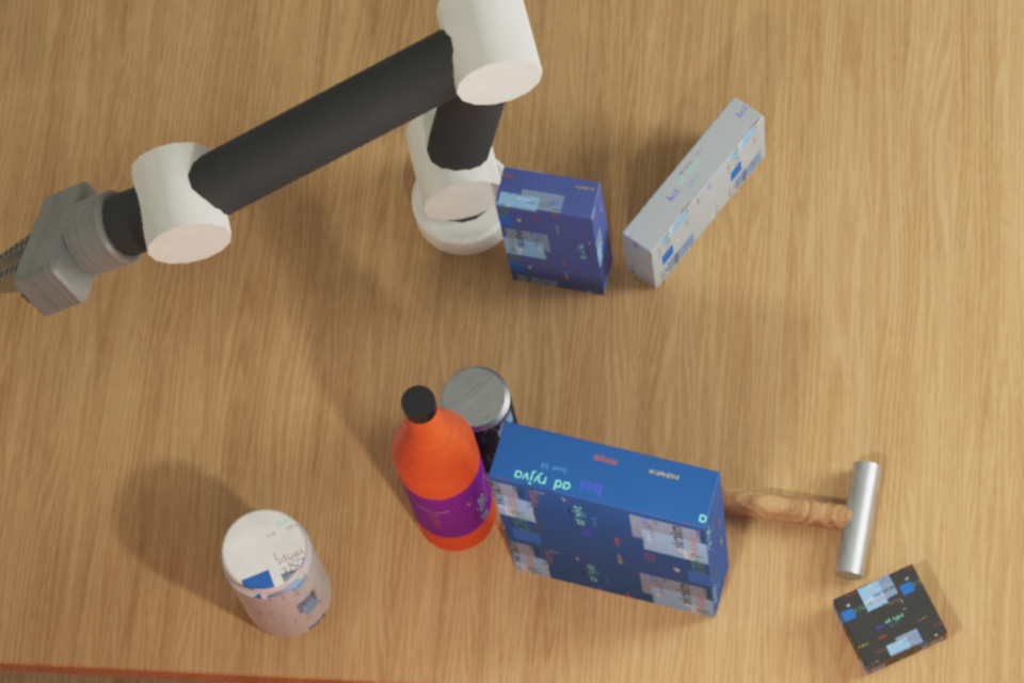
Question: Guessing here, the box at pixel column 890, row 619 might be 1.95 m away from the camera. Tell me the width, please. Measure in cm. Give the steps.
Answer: Distance ≈ 280.1 cm
Edges: (848, 638), (930, 600)
Size in the image = √((930 − 848)² + (638 − 600)²) = 90 px
Focal length ≈ 3040 px
Physical size = distance × size in the image / focal length = 280.1 × 90 / 3040 = 8.3 cm
